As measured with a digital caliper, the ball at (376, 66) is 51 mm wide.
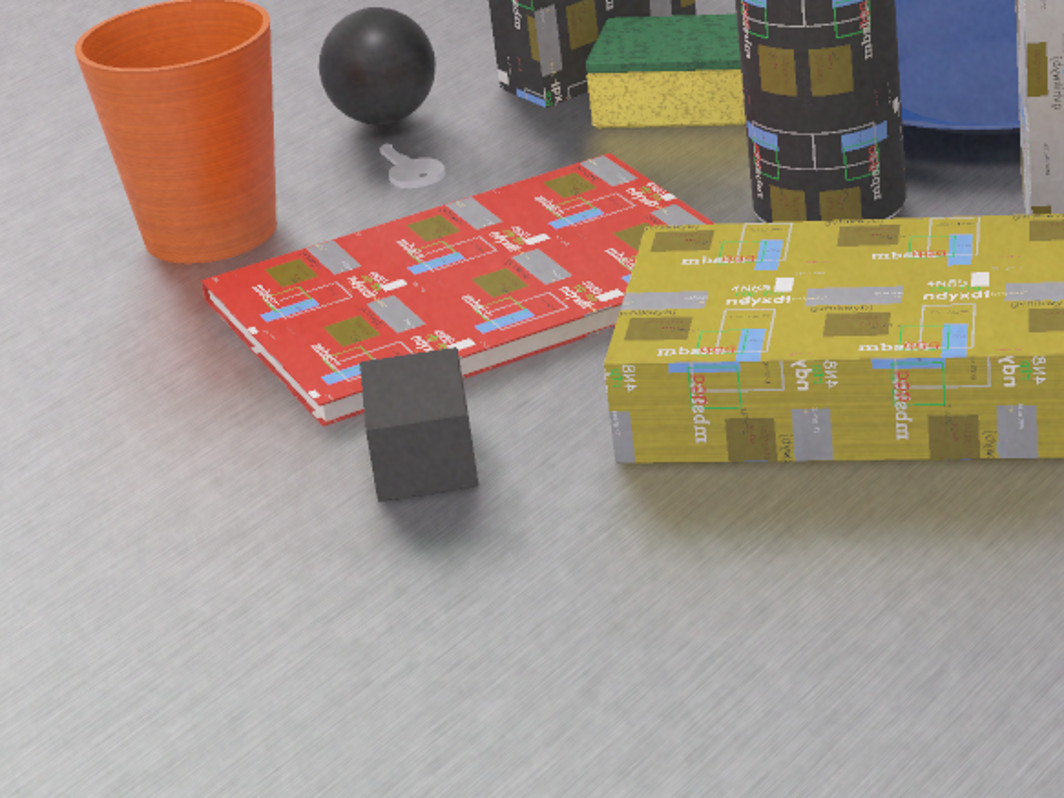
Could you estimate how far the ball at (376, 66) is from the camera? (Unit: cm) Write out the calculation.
True size ~ 5.1 cm, as given
Edges: (320, 65), (435, 65)
Size in the image = 435 - 320 = 115 px
Focal length ~ 2580 px
Distance = focal length * true size / size in the image = 2580 * 5.1 / 115 = 114.4 cm
